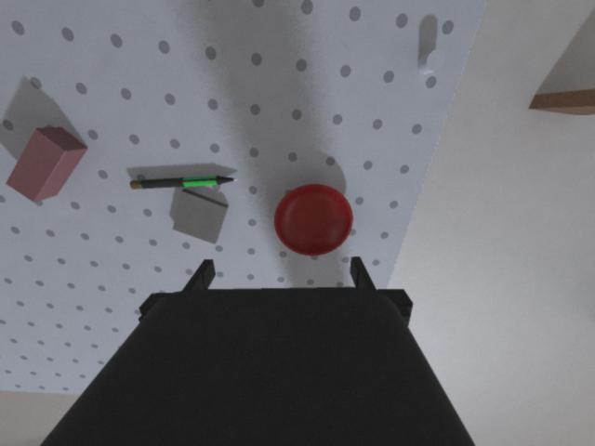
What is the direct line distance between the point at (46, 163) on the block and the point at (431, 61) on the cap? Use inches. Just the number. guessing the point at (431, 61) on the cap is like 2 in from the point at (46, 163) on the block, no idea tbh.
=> 14.5
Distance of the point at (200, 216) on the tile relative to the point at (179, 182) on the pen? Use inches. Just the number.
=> 1.7
